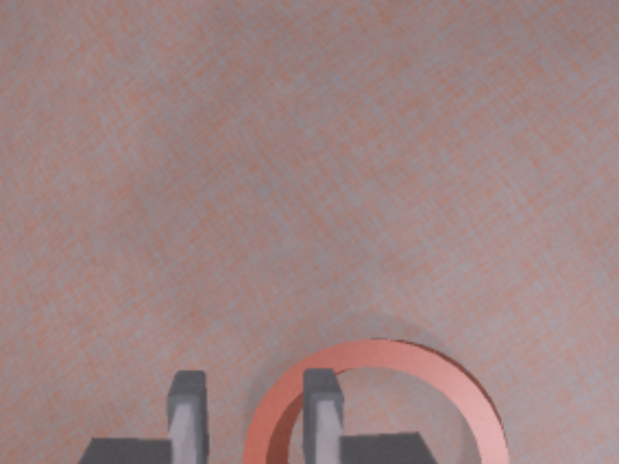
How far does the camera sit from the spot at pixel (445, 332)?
205 millimetres
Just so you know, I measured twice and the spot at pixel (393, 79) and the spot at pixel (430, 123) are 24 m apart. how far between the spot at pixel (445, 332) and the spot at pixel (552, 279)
44 millimetres
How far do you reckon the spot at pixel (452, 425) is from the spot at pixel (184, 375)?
119 millimetres
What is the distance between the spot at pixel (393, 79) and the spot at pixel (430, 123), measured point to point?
It looks closer to 24 millimetres, so I'd double-check that 24 m.
